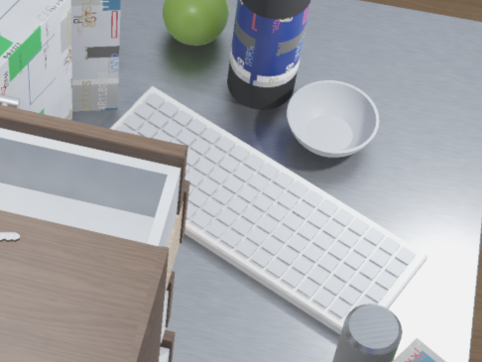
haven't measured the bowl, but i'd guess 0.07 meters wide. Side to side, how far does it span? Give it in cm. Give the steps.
Depth ≈ 157.1 cm
Edge pixels: (302, 87), (362, 147)
Size in pixels = √((362 − 302)² + (147 − 87)²) = 85 px
Focal length ≈ 1440 px
Actual size = depth × size in pixels / focal length = 157.1 × 85 / 1440 = 9.3 cm
